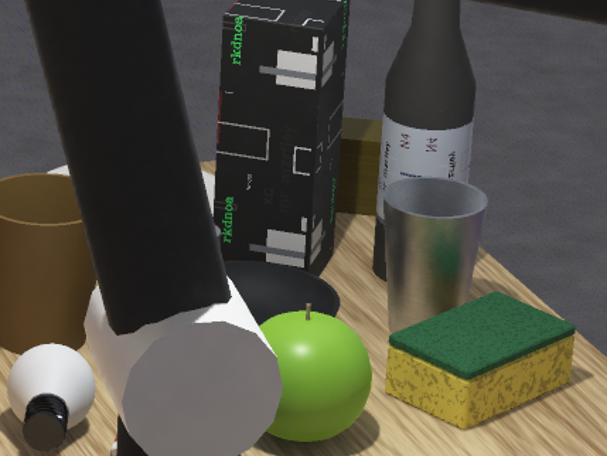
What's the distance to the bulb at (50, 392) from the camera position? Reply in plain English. The distance from the camera to the bulb at (50, 392) is 6.2 feet.
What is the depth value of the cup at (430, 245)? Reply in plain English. The cup at (430, 245) is at a depth of 6.7 feet.
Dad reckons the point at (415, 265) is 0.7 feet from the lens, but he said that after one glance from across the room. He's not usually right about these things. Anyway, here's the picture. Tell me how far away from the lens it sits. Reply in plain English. The range from the camera to the point at (415, 265) is 6.7 feet.
